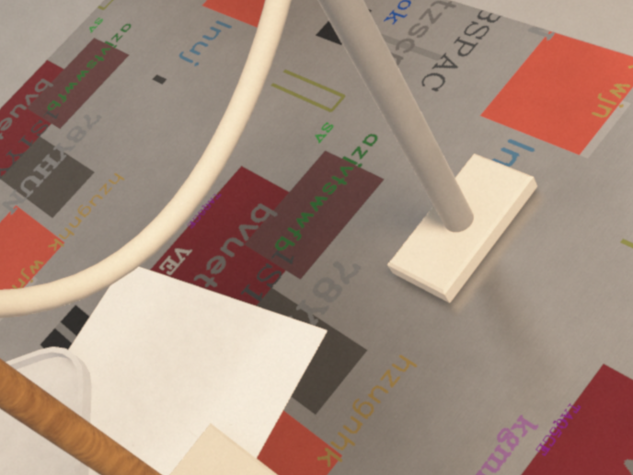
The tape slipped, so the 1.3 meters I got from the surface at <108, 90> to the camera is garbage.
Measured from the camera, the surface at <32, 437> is 0.747 meters away.
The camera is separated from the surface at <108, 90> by 0.956 meters.
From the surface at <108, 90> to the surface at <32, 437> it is 0.355 meters.
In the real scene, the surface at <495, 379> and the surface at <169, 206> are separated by 0.243 meters, point to point.
